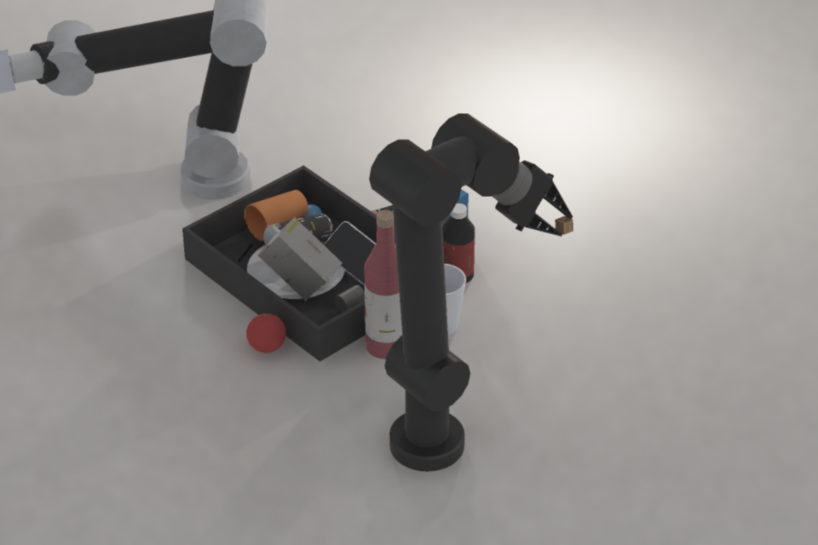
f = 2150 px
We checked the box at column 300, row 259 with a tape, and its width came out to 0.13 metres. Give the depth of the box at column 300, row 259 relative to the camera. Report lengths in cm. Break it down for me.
Real size ≈ 13.0 cm (given)
Opposite edges: (275, 235), (325, 283)
Size in the image = √((325 − 275)² + (283 − 235)²) = 69 px
Distance = focal length × real size ÷ size in the image = 2150 × 13.0 ÷ 69 = 405.1 cm
